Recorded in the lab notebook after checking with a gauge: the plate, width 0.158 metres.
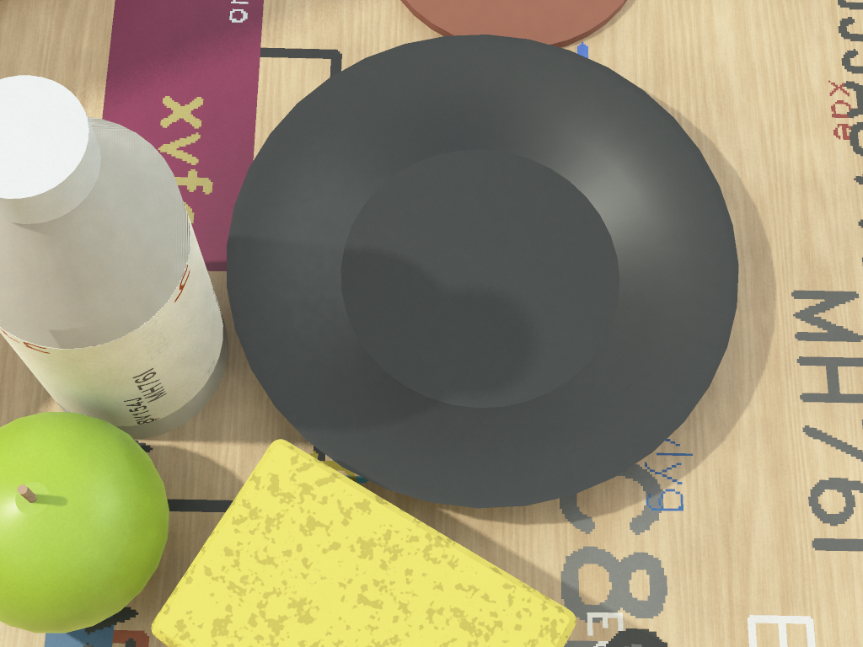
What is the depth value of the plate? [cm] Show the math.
Real span = 15.8 cm (your figure)
Edge pixels: (227, 271), (737, 271)
Apparent span = 737 − 227 = 510 px
Focal length ≈ 1370 px
Distance from the camera = focal length × real span ÷ apparent span = 1370 × 15.8 ÷ 510 = 42.4 cm
